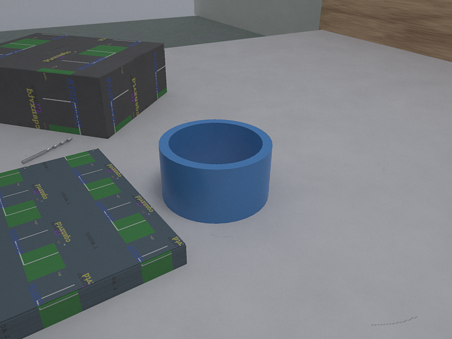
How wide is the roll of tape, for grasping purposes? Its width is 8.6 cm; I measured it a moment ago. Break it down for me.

True size = 8.6 cm (your figure)
There's nothing to calculate: the width is 8.6 cm.
